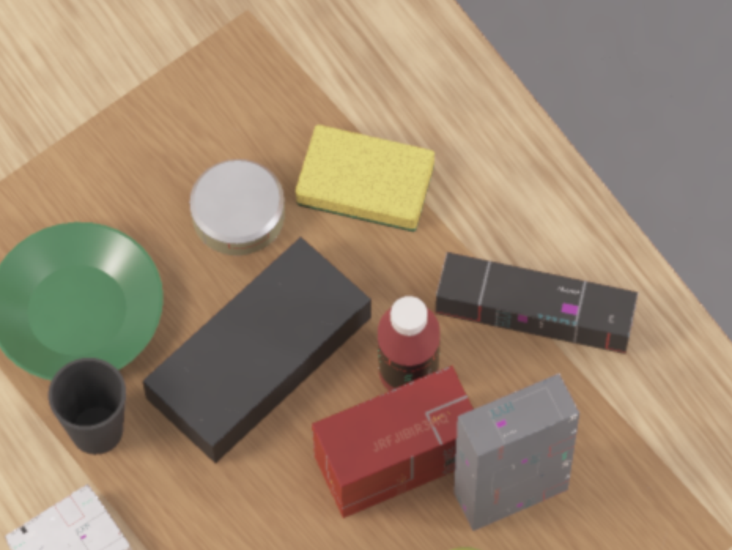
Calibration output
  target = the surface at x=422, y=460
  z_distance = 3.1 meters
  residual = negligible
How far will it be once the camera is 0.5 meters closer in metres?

2.6 meters

